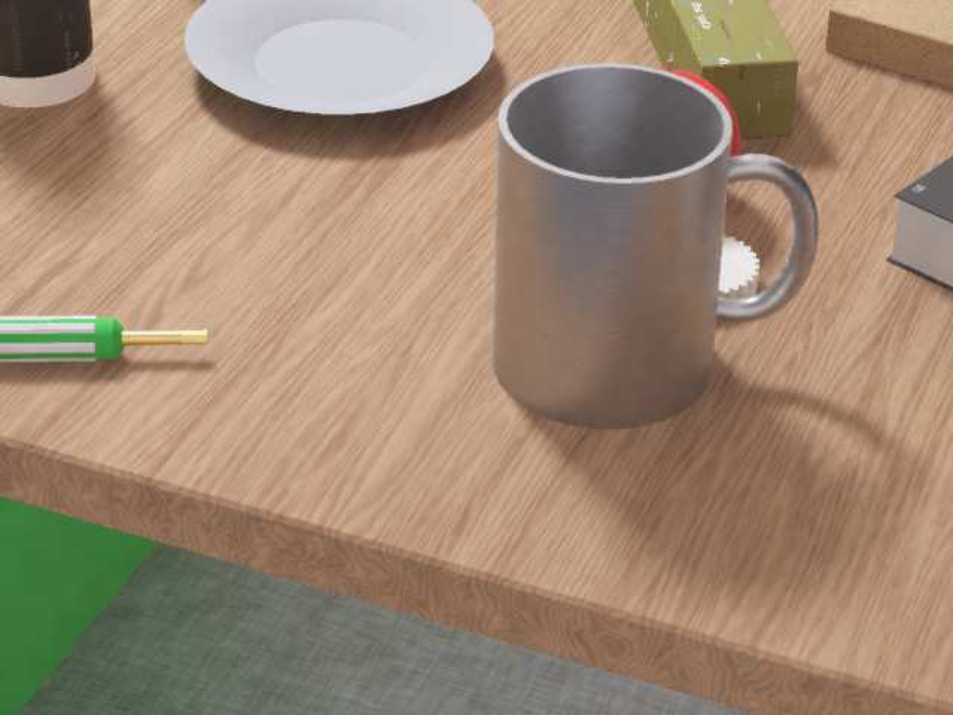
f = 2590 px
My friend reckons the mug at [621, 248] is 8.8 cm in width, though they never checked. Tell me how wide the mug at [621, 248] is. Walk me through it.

Depth ≈ 97.5 cm
Opposite edges: (496, 243), (815, 250)
Size in the image = √((815 − 496)² + (250 − 243)²) = 319 px
Real size = depth × size in the image / focal length = 97.5 × 319 / 2590 = 12.0 cm
